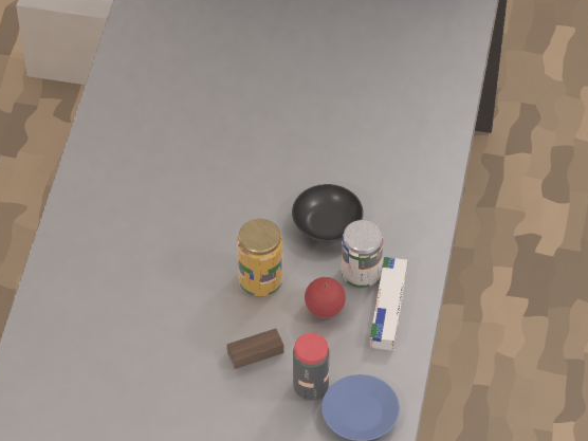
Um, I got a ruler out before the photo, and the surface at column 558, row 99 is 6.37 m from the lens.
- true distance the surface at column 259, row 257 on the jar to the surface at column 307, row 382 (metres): 0.32
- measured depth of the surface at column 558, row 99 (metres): 6.37
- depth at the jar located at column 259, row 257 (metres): 4.82
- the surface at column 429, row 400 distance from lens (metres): 5.73
